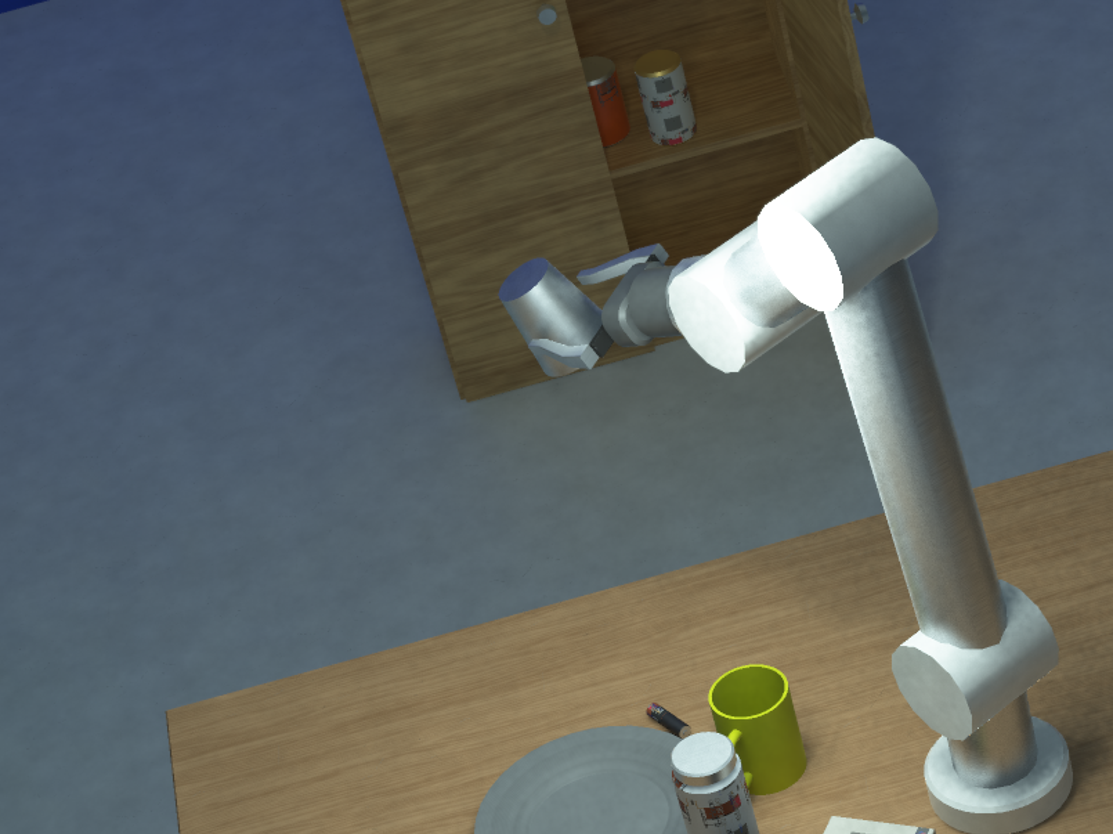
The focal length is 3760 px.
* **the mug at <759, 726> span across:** 0.06m
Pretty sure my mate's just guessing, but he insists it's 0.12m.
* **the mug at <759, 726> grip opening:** 0.06m
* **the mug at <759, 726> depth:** 3.35m
